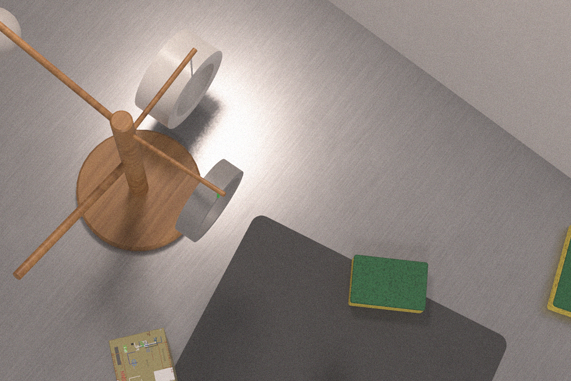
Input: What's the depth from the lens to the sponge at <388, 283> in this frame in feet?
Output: ~4.2 ft
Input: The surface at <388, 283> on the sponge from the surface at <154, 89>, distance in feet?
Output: ~1.2 ft
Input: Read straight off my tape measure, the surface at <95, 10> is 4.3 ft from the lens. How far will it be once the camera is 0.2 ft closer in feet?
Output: 4.1 ft
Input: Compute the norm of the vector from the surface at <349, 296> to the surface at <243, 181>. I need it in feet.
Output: ~0.6 ft
